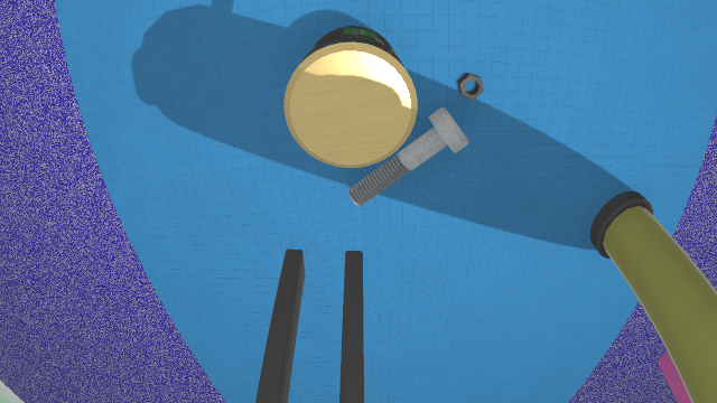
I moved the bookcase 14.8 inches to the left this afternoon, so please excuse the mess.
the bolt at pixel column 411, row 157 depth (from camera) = 11.7 inches
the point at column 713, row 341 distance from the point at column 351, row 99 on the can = 13.2 inches
